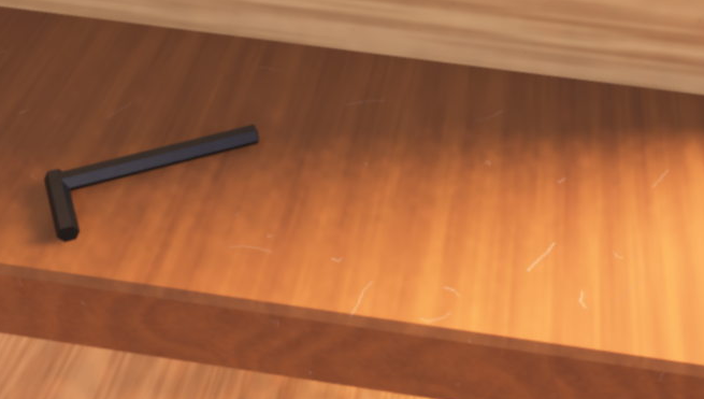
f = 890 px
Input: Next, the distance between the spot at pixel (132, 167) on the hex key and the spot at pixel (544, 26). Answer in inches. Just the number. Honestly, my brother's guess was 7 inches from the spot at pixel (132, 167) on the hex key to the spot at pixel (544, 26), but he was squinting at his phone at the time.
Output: 5
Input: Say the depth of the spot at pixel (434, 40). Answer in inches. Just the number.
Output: 11
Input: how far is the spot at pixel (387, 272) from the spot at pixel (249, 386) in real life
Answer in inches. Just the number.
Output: 34
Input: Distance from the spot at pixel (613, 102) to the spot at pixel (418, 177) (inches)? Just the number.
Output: 3
